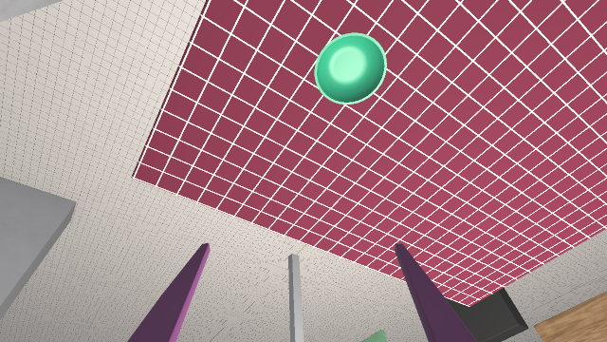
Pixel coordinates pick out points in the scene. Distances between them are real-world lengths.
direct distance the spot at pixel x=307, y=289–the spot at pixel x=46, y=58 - 1723 mm
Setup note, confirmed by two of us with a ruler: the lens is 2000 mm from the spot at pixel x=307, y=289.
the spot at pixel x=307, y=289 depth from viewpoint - 2000 mm
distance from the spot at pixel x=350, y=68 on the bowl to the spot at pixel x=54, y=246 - 1887 mm
